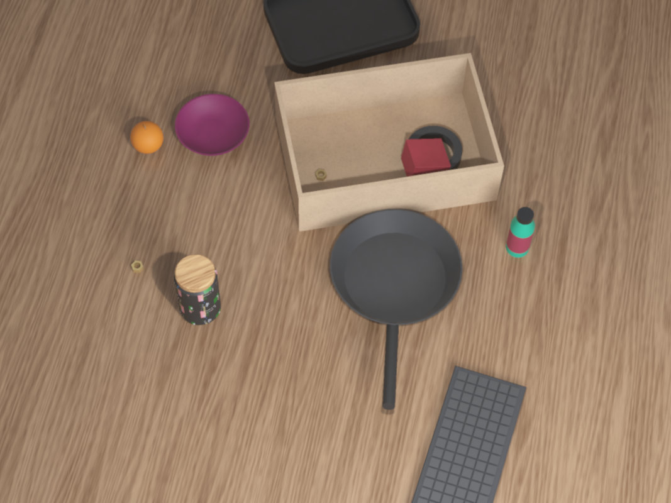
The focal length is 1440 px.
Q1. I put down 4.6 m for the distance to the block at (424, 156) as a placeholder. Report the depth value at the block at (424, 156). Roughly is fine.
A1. 2.7 m

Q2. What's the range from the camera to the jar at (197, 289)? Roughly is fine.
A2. 2.5 m

